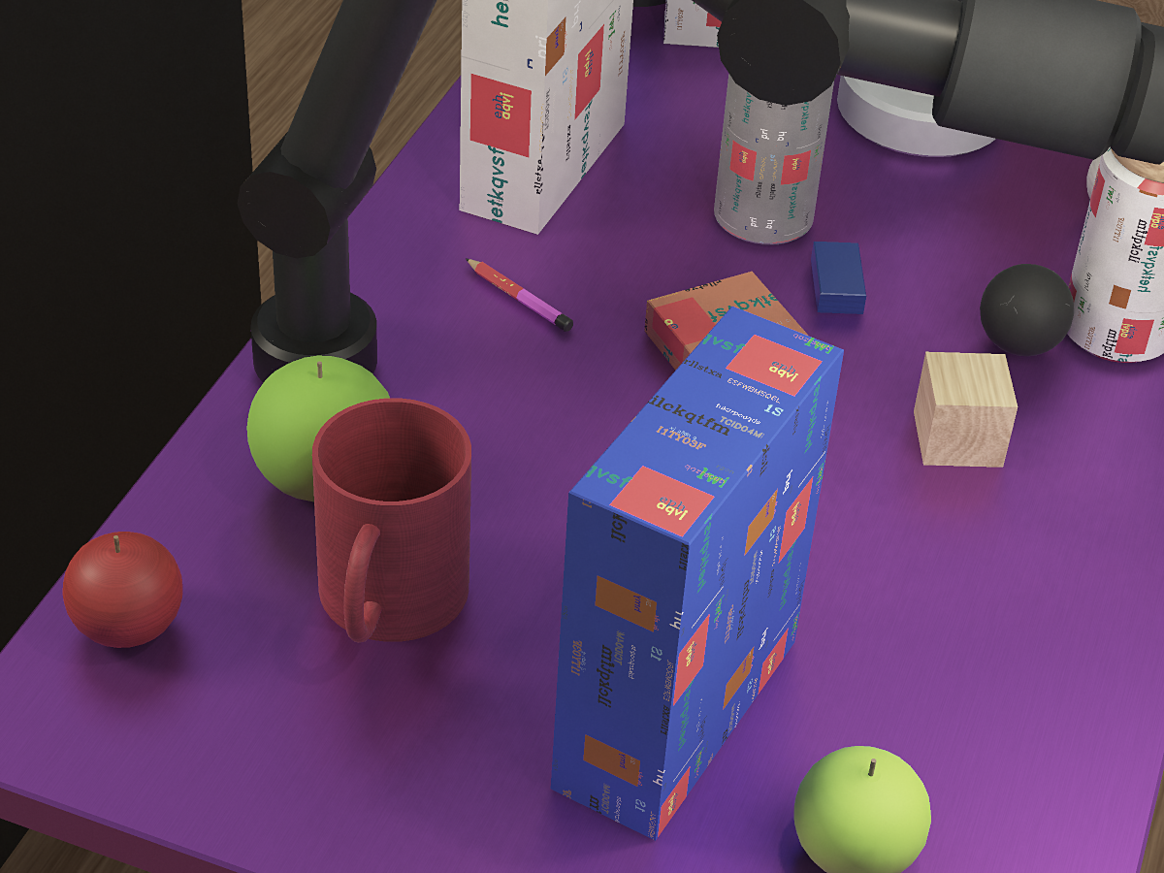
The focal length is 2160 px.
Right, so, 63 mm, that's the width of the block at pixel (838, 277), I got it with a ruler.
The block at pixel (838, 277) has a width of 63 mm.
